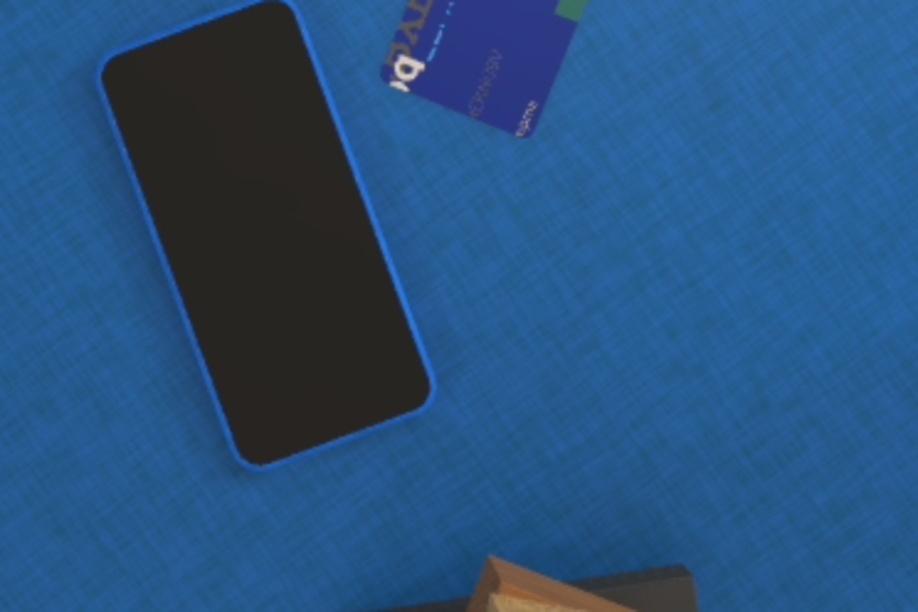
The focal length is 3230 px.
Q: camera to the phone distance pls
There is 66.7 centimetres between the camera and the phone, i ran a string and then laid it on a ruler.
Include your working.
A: Depth ≈ 66.7 cm (your figure)
Answer: 66.7 cm
